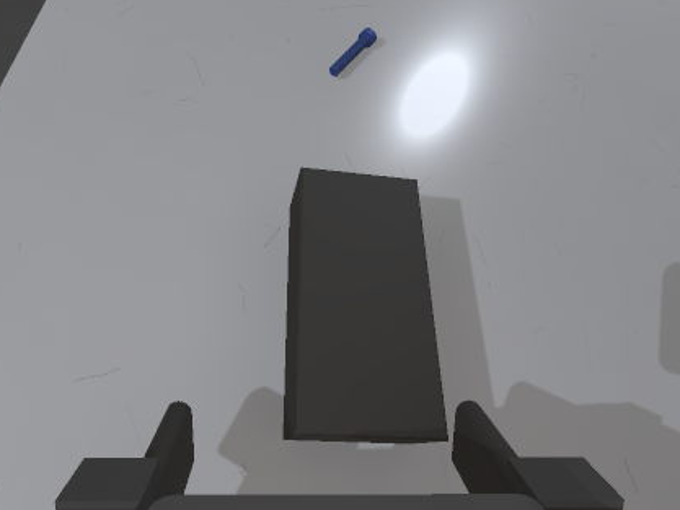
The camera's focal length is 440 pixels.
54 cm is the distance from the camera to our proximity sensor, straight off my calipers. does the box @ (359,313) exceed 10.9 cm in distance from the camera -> yes
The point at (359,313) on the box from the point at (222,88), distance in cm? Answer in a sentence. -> The direct distance between the point at (359,313) on the box and the point at (222,88) works out to 14 cm.
